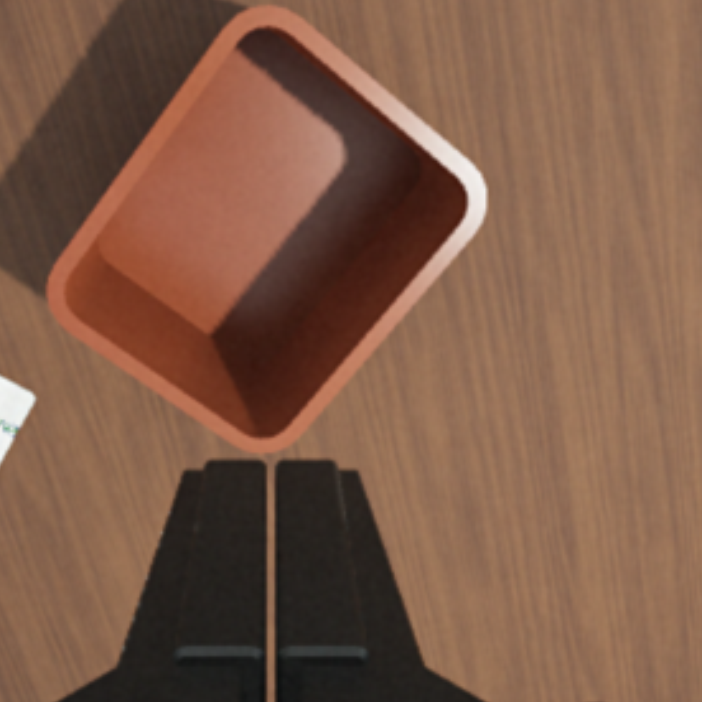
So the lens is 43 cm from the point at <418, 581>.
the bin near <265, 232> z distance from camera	36.1 cm
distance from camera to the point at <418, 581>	43 cm
